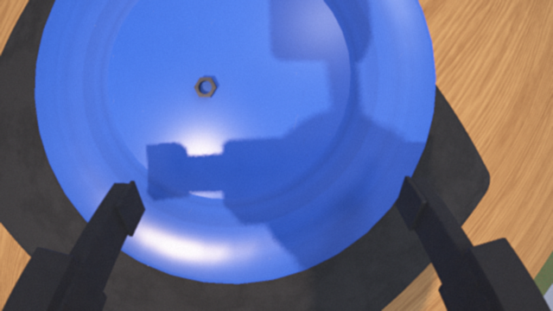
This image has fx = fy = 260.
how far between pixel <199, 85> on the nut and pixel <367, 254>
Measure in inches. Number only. 5.8
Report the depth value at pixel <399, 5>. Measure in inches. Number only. 4.4
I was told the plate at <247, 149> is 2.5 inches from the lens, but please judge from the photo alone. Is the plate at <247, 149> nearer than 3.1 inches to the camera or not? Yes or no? no
